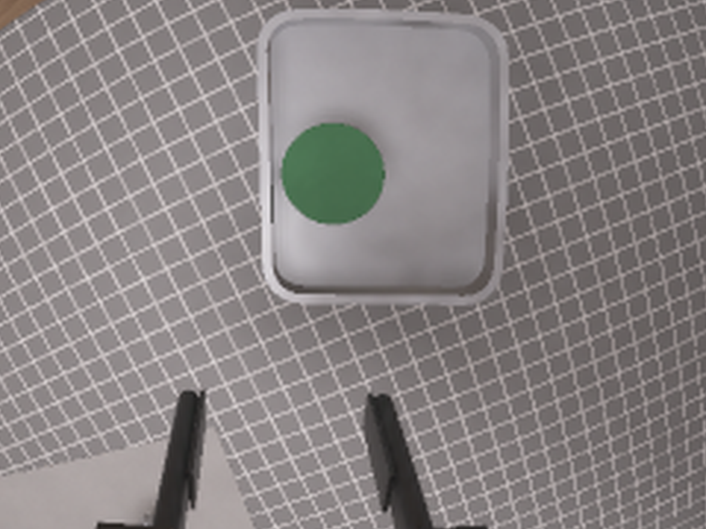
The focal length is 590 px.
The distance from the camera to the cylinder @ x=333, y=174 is 22.4 centimetres.
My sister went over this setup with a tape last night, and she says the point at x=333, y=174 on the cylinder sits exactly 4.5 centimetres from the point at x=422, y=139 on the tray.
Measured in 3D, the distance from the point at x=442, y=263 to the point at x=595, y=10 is 13.7 centimetres.
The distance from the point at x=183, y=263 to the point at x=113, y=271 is 3.3 centimetres.
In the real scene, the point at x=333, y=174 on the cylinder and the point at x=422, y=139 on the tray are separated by 4.5 centimetres, point to point.
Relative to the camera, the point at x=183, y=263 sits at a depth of 24.9 centimetres.
